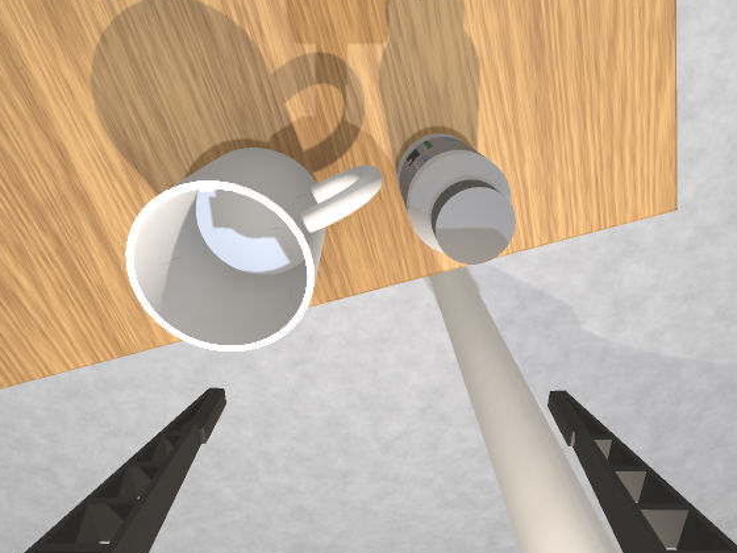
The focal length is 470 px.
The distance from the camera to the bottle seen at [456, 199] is 17.2 centimetres.
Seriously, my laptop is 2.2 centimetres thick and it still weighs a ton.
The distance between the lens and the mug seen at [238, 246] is 27.6 centimetres.
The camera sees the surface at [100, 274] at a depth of 28.6 centimetres.
